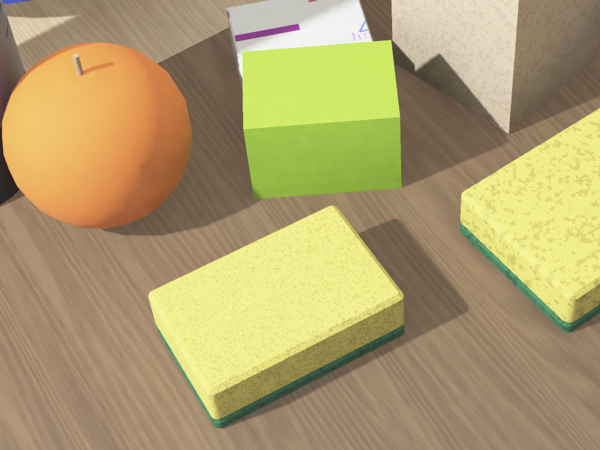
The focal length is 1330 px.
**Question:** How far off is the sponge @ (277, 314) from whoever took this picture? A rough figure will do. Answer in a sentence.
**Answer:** The range from the camera to the sponge @ (277, 314) is 0.52 m.

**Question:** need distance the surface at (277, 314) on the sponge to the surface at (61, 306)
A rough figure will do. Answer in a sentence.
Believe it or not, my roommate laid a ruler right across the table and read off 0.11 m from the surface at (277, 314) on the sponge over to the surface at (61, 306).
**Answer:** Measured in 3D, the distance from the surface at (277, 314) on the sponge to the surface at (61, 306) is 0.11 m.

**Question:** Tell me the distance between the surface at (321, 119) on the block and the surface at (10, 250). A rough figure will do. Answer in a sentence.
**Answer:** The surface at (321, 119) on the block and the surface at (10, 250) are 0.16 m apart.

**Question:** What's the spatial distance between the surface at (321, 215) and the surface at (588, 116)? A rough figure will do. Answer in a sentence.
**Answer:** The surface at (321, 215) and the surface at (588, 116) are 0.14 m apart.

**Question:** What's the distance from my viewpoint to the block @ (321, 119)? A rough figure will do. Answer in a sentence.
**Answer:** The camera is separated from the block @ (321, 119) by 0.6 m.

